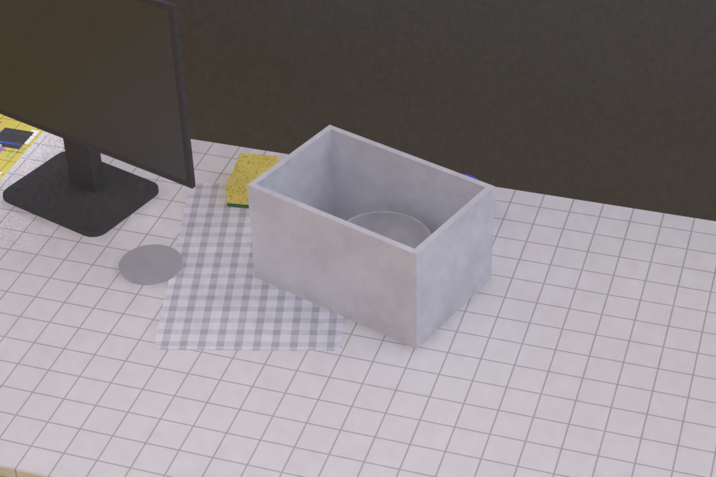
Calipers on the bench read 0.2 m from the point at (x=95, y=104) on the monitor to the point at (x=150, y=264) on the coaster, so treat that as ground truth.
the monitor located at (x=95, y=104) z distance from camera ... 1.8 m
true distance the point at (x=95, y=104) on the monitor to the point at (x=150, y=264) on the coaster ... 0.2 m
